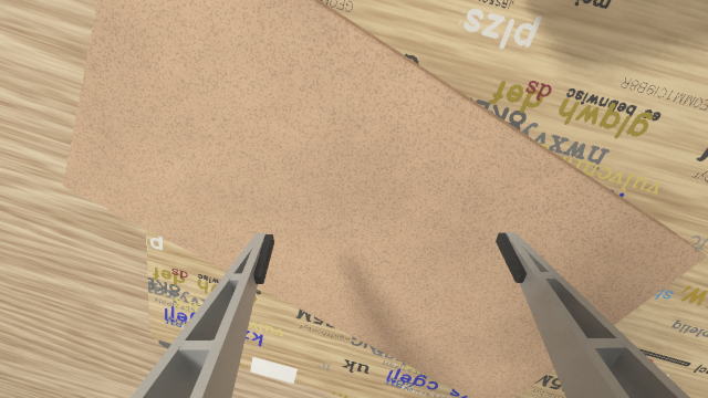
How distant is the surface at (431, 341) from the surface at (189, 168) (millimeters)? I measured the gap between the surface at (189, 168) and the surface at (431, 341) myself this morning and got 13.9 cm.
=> 139 mm
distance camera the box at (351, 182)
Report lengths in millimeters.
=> 142 mm
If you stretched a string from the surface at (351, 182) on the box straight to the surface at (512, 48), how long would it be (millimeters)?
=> 82 mm
